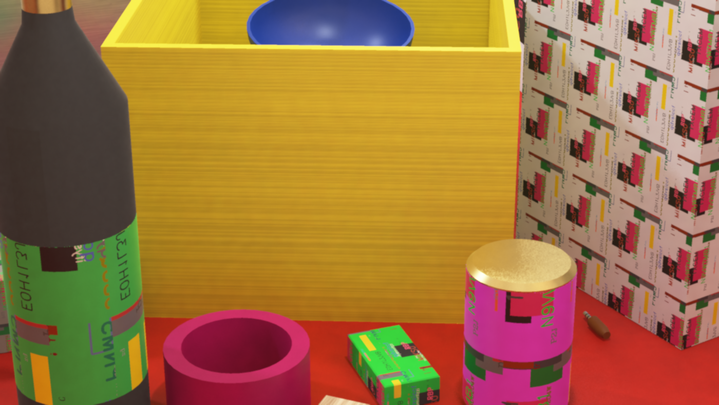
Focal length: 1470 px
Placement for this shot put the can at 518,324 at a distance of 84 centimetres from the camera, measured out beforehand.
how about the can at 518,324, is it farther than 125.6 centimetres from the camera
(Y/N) N
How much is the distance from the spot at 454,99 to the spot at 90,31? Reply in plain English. Going straight from the spot at 454,99 to the spot at 90,31 covers 60.8 centimetres.
